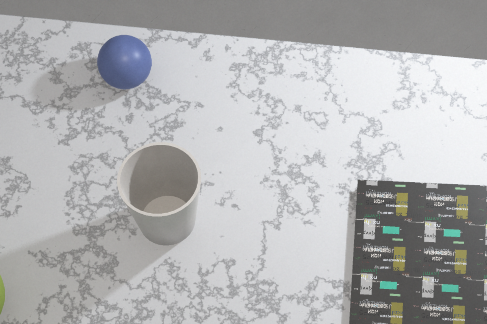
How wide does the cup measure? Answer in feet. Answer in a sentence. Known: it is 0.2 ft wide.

The cup has a width of 0.2 ft.

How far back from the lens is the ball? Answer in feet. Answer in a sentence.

The scene depth at the ball is 4.8 ft.

